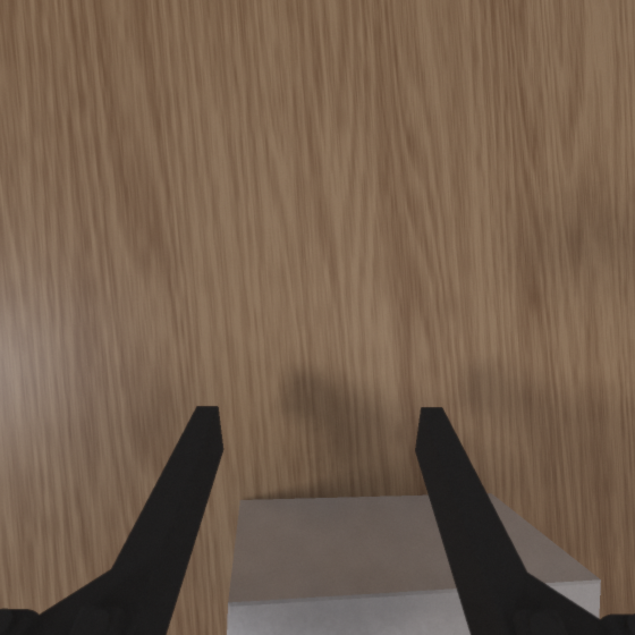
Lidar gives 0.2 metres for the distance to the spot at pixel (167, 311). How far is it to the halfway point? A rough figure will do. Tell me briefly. That would be 0.1 metres.
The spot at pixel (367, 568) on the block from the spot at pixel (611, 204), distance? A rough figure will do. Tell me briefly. 0.24 metres
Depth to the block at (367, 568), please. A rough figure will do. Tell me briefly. The depth is 0.15 metres.
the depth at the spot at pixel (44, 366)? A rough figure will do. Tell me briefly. The depth is 0.19 metres.
